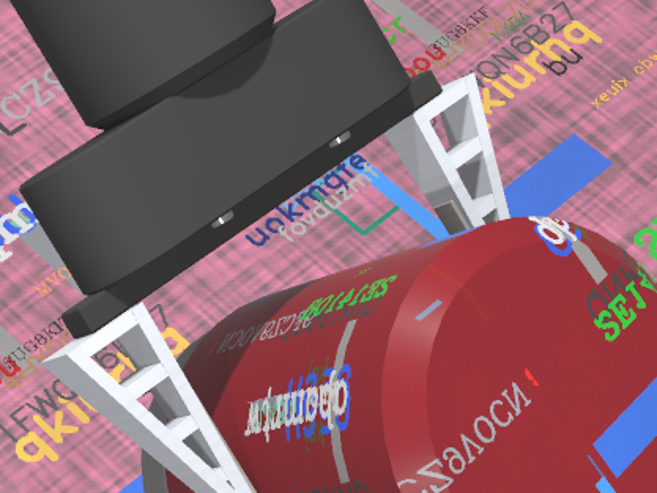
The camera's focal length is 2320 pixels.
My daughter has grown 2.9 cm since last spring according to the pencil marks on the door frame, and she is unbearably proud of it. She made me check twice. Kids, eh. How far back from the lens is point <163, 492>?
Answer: ~51.5 cm
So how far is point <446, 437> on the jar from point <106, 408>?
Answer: ~7.3 cm
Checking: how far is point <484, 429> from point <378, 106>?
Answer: ~8.5 cm
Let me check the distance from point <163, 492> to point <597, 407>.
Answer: ~11.4 cm
